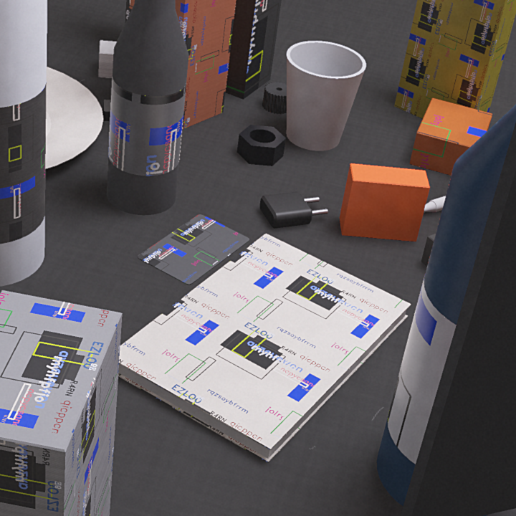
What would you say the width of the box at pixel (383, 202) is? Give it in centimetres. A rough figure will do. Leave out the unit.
7
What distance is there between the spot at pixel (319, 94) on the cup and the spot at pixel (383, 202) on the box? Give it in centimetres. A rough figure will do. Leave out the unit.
14
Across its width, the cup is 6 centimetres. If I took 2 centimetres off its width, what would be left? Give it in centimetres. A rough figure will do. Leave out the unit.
4
